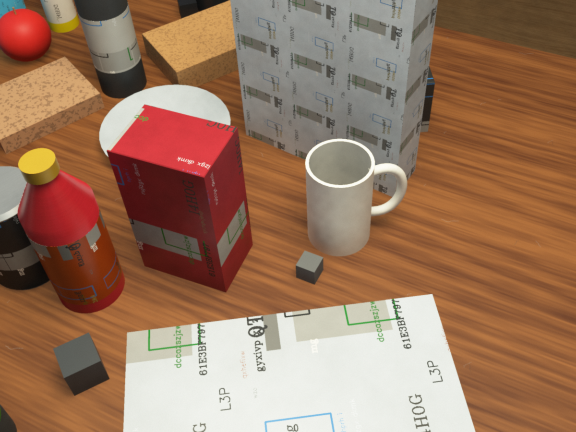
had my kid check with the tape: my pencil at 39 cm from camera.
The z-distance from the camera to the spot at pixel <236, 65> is 92 cm.
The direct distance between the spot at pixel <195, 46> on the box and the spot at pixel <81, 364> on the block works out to 46 cm.
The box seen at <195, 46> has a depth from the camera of 90 cm.
